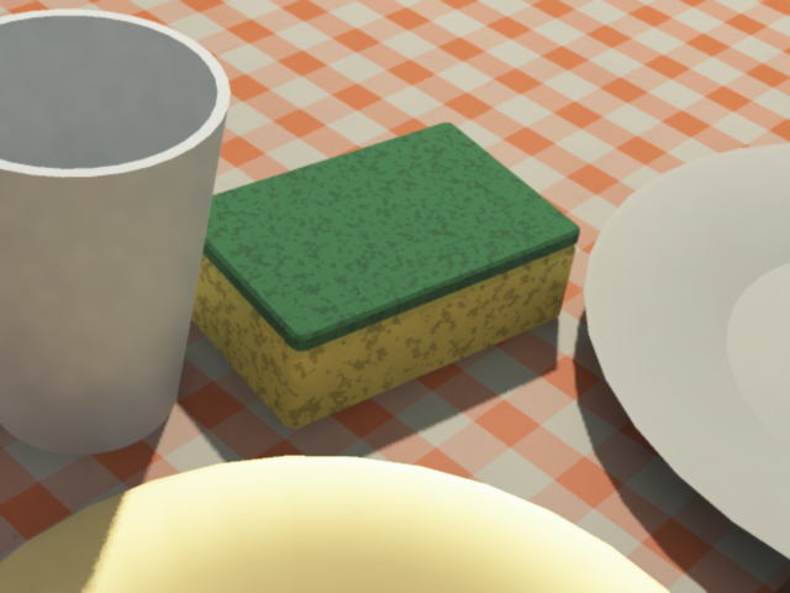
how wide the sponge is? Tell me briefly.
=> Around 7.5 cm across.
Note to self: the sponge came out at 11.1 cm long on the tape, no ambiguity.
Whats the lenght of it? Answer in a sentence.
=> It's 11.1 cm long.
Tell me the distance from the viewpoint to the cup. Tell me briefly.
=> 32.7 cm.
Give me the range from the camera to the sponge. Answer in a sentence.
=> The camera is 40.3 cm from the sponge.
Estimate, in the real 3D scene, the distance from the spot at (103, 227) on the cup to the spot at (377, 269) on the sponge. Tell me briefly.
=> Straight line: 9.9 cm.
